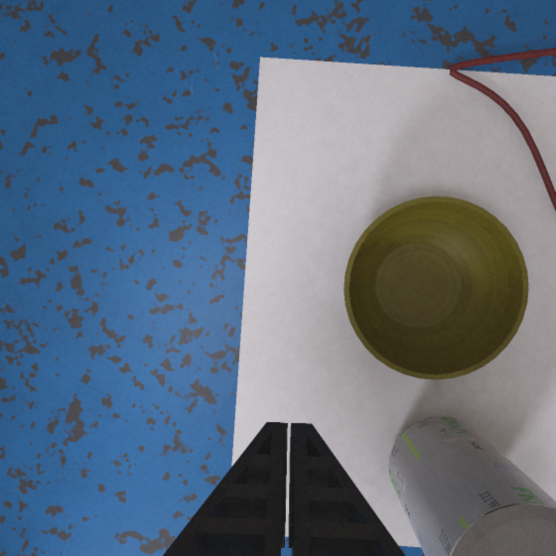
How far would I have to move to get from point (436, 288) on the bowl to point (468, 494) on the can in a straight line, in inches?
5.1in.
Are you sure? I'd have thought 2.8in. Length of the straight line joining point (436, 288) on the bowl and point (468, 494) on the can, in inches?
5.1in.
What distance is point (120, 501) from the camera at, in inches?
12.8in.
